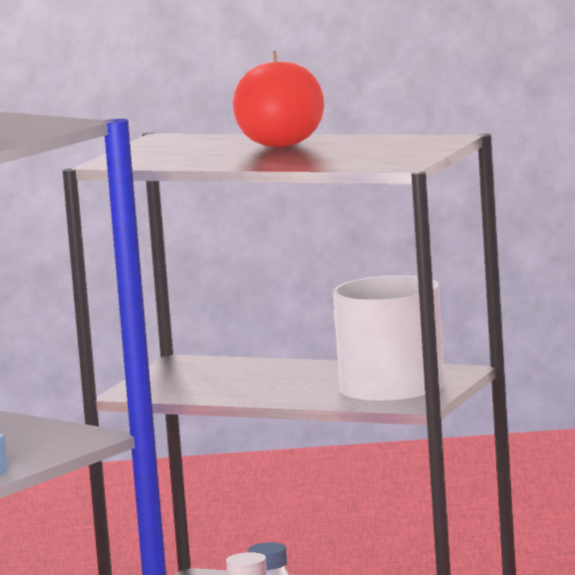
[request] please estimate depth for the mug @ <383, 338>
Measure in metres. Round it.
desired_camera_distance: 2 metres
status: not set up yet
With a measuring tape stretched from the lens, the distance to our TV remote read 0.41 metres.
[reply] 2.7
